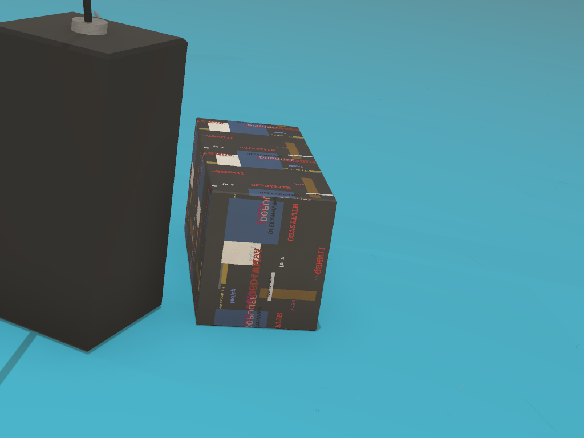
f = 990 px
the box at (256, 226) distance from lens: 511 millimeters
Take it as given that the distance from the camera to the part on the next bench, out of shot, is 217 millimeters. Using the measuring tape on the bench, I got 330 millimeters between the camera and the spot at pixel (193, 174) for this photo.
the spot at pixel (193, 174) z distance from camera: 330 millimeters
